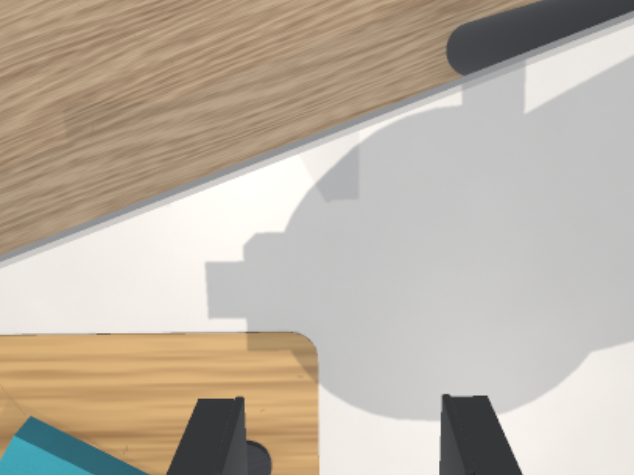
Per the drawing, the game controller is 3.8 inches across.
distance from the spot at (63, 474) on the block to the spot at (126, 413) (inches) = 1.2
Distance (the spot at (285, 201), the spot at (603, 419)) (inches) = 5.9
